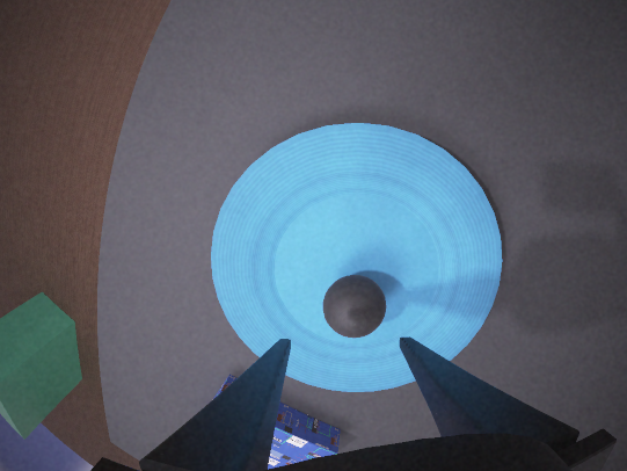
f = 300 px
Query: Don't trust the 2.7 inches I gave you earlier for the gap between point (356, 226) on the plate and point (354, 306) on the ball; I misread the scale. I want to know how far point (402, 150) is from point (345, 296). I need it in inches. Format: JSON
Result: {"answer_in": 3.4}
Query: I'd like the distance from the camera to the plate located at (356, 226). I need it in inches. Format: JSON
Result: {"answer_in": 7.2}
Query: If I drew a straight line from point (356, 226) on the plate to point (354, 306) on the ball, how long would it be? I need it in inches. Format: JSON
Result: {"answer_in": 2}
